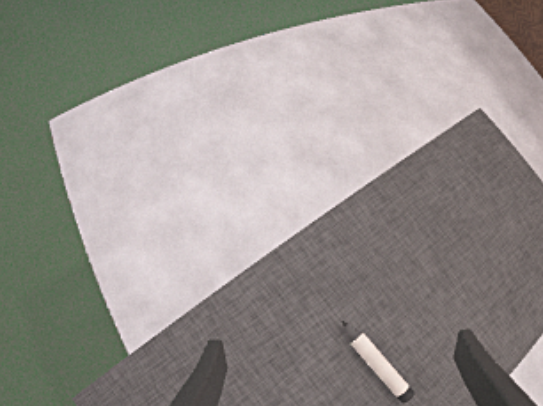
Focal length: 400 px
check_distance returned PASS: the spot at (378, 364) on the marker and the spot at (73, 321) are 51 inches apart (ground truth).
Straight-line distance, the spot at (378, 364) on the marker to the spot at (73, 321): 51 inches.
